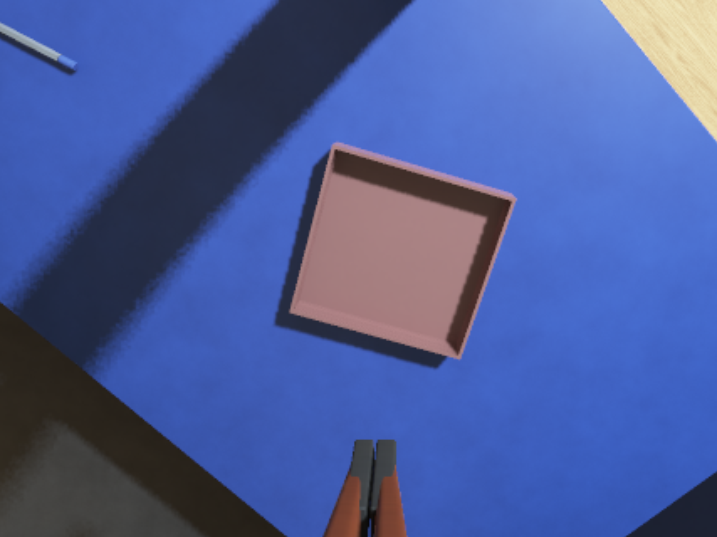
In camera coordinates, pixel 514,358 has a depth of 49.7 cm.
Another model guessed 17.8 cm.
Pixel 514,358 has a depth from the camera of 49.7 cm.
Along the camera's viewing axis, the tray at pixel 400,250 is 47.2 cm out.
